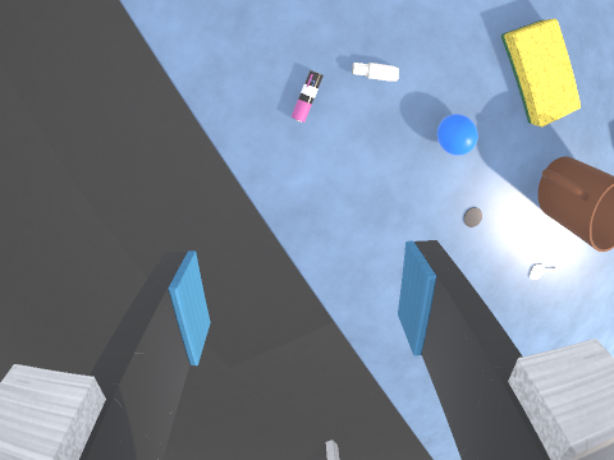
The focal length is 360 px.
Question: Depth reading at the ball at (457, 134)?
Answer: 31.6 cm

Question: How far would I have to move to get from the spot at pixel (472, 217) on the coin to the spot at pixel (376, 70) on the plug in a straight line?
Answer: 20.5 cm

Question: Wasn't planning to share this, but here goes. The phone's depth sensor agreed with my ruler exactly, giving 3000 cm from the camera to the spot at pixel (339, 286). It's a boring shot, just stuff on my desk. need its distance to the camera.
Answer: 3000 cm can't be right. It looks like about 42.7 cm.

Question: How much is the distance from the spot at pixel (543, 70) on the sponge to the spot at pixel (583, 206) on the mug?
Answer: 15.1 cm

